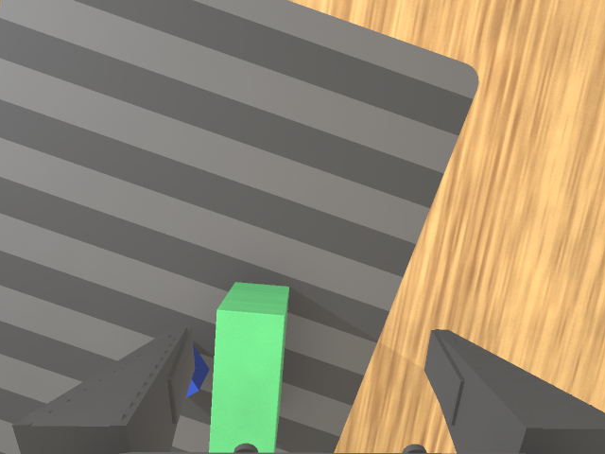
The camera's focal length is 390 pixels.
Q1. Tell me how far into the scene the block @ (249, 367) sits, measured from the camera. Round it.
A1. Estimated at 8 in.

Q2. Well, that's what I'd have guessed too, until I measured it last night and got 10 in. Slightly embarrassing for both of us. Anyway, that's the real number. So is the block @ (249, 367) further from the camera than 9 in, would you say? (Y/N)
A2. Y

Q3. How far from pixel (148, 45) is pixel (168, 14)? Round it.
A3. Straight line: 1 in.

